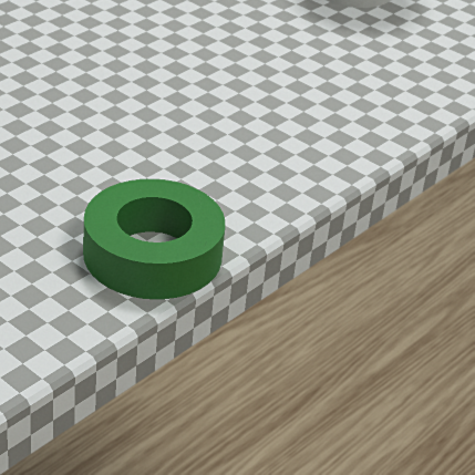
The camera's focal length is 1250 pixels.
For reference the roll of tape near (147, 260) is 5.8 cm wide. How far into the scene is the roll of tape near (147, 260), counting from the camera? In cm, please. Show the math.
Actual size: about 5.8 cm (your figure)
Edge pixels: (83, 232), (222, 245)
Size in the image = sqrt((222 - 83)^2 + (245 - 232)^2) = 140 px
Depth = focal length * actual size / size in the image = 1250 * 5.8 / 140 = 51.8 cm
